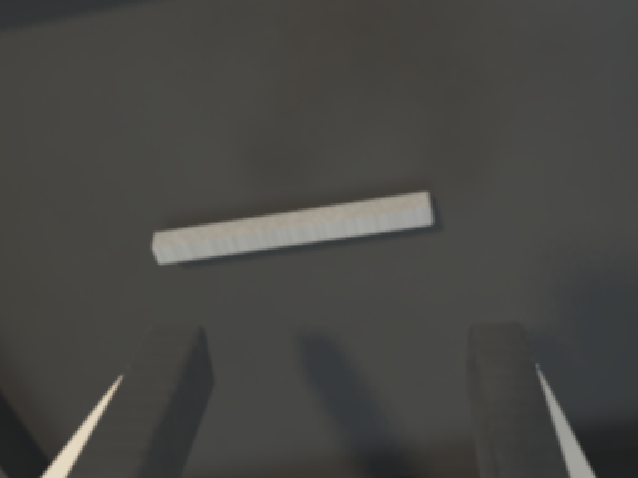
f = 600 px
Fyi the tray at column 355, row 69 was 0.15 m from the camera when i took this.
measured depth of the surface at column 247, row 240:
0.169 m
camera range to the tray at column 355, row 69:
0.15 m
